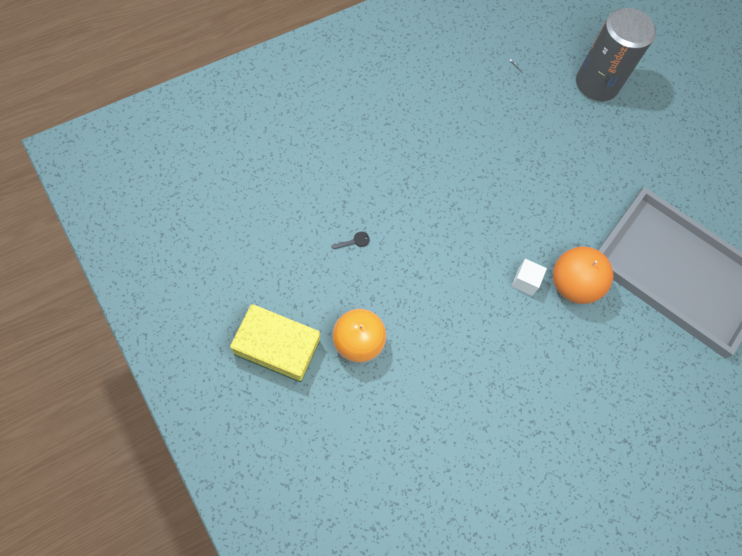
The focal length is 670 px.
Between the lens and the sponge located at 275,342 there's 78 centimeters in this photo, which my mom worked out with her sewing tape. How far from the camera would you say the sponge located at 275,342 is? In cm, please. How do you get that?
Depth = 78.0 cm (given)
No estimate is needed, so the answer is 78.0 cm.
